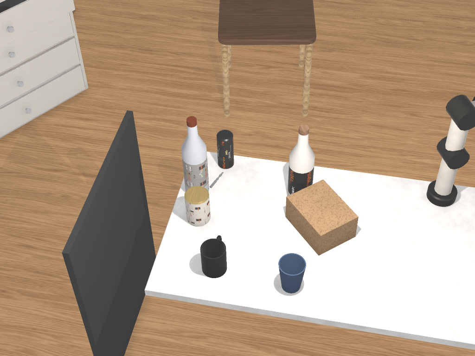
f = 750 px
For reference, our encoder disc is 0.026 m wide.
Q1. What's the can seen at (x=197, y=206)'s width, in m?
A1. 0.07 m

